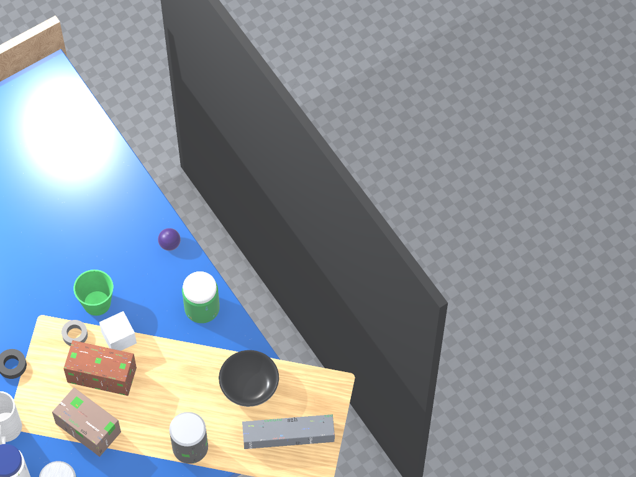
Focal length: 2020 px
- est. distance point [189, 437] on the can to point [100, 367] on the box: 0.25 metres
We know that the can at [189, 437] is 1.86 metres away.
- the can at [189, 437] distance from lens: 1.86 metres
